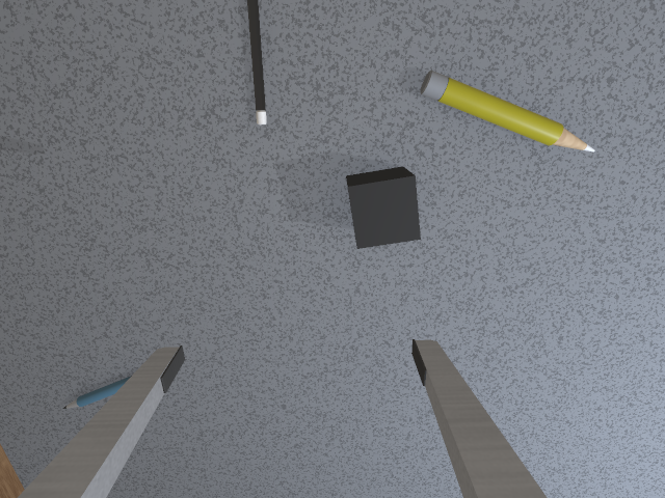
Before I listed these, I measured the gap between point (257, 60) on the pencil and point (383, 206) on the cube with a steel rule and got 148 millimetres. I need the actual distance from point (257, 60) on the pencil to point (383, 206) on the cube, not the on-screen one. 148 millimetres
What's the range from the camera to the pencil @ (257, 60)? 272 millimetres
